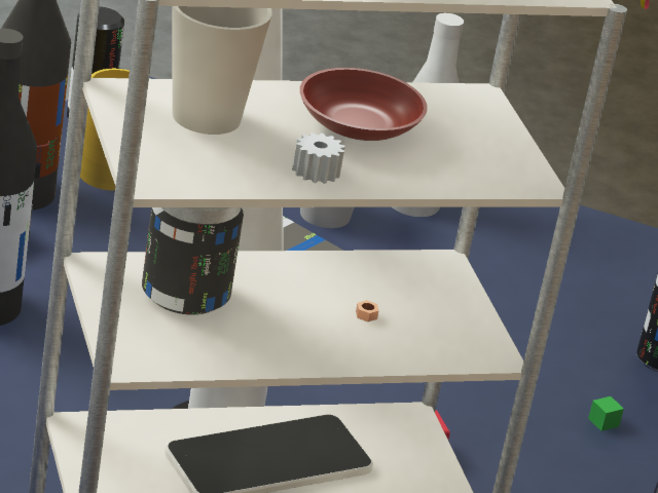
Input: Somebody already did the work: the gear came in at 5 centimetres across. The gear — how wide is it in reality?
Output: 5 centimetres.
